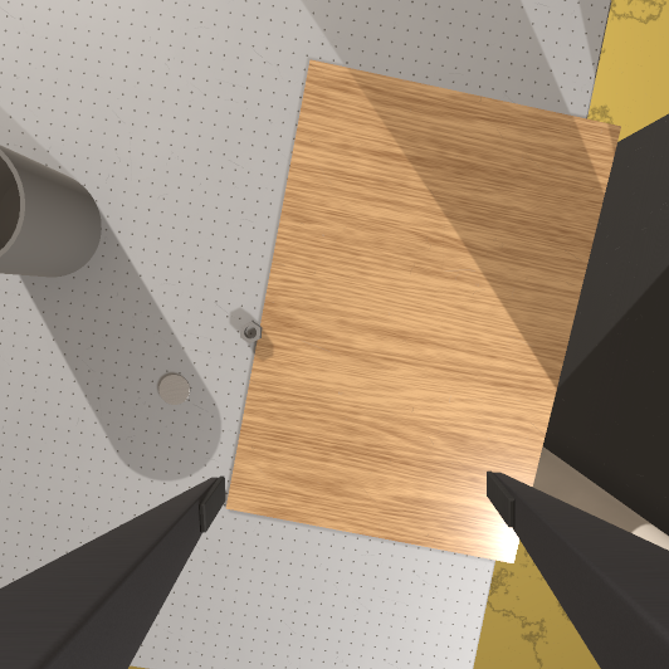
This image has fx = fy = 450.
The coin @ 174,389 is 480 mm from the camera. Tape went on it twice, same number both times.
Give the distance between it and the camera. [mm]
Based on your figure, 480 mm.
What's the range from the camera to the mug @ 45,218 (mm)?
Depth: 381 mm.
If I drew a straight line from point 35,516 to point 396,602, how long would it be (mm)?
It comes to 413 mm.
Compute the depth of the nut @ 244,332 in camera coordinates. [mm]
467 mm.
